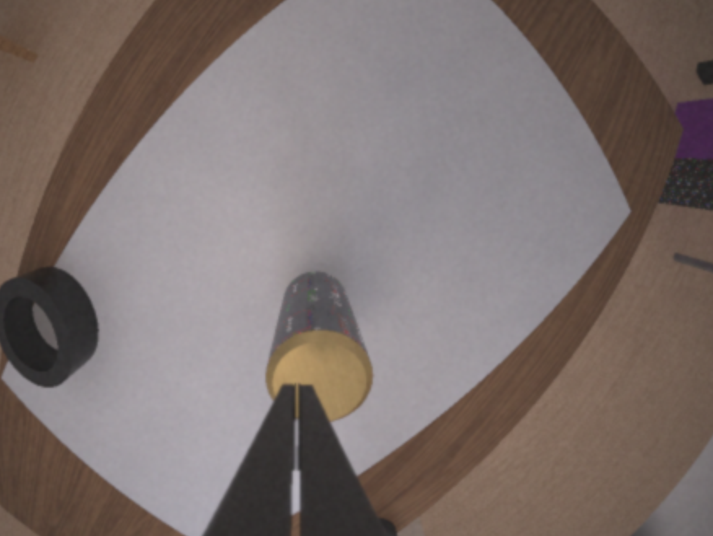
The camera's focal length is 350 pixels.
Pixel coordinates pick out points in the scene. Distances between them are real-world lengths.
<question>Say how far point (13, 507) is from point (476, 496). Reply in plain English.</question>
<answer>They're about 191.2 cm apart.</answer>
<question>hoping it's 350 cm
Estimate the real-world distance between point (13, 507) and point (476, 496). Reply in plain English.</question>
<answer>I'd say 191.2 cm.</answer>
